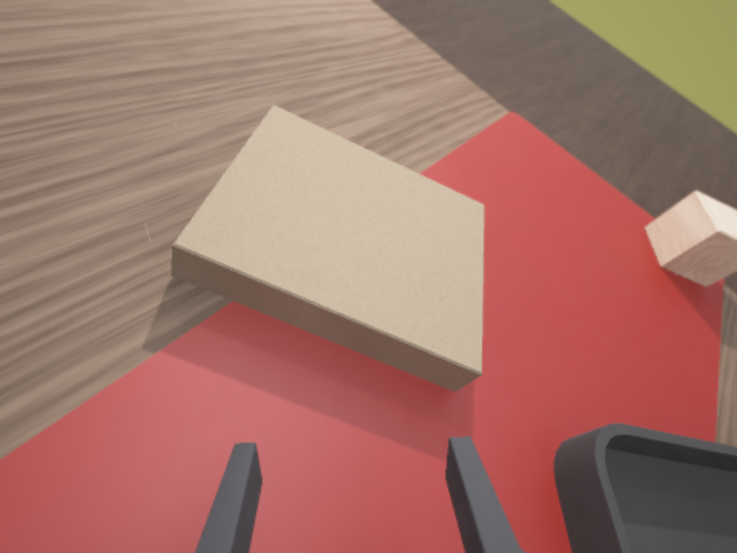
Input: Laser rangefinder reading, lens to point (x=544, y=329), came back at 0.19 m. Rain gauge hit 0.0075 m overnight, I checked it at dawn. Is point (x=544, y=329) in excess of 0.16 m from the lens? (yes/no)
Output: Yes.
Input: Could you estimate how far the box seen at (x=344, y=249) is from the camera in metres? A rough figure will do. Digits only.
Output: 0.15
